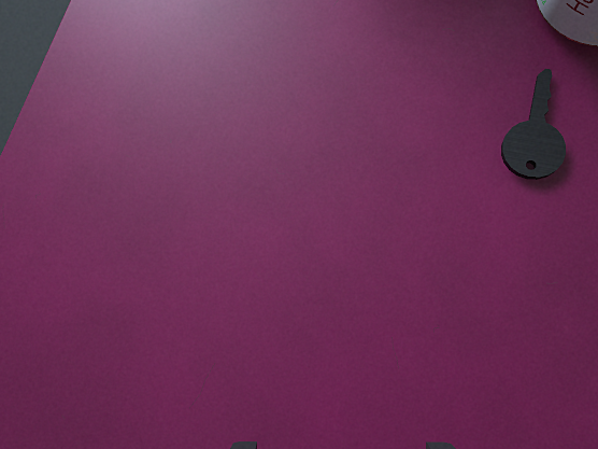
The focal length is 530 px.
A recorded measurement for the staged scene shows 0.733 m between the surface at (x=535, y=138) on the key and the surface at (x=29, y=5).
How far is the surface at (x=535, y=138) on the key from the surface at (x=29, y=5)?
0.733 m

